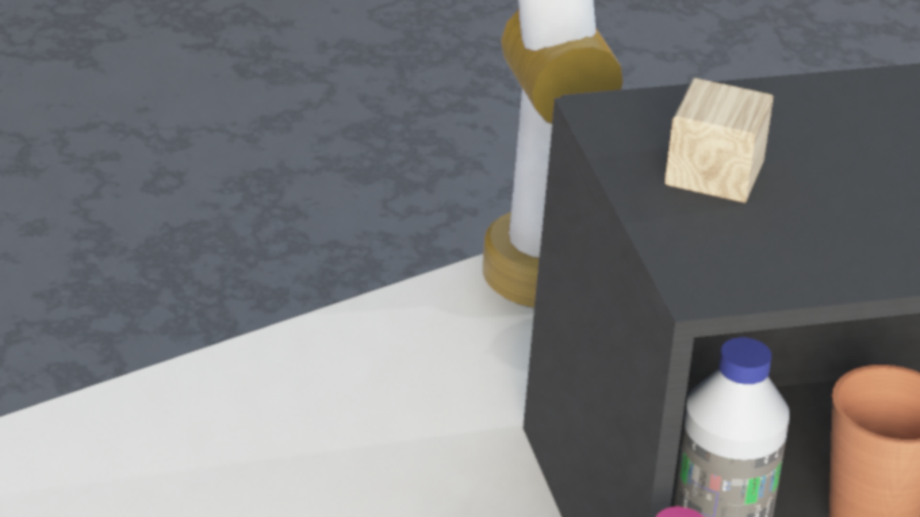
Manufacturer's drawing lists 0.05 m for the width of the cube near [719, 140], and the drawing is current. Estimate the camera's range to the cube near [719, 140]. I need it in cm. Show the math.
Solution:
True size ≈ 5.0 cm, as given
Endpoints: (672, 129), (763, 150)
Apparent size = √((763 - 672)² + (150 - 129)²) = 93 px
Focal length ≈ 2620 px
Depth = focal length × true size / apparent size = 2620 × 5.0 / 93 = 140.9 cm
